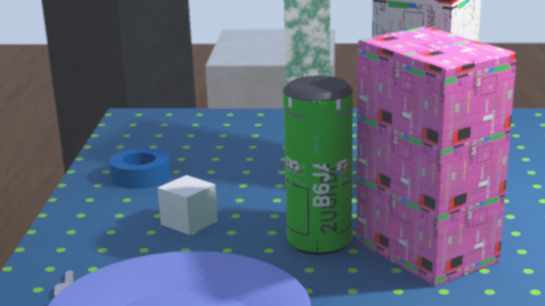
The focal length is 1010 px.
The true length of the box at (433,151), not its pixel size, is 191 mm.
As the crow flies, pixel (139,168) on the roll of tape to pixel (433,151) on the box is 323 mm.
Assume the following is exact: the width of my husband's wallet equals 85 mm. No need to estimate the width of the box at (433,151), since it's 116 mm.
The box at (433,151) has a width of 116 mm.
